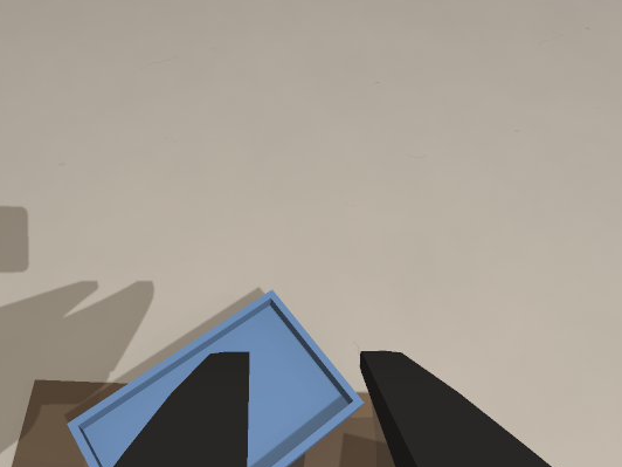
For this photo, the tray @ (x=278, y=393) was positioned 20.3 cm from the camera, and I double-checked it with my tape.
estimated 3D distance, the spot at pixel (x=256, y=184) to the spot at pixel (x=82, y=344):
11.3 cm.
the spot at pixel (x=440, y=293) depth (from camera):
24.1 cm.
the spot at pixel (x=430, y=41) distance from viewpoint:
33.9 cm.
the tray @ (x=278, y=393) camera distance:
20.3 cm.
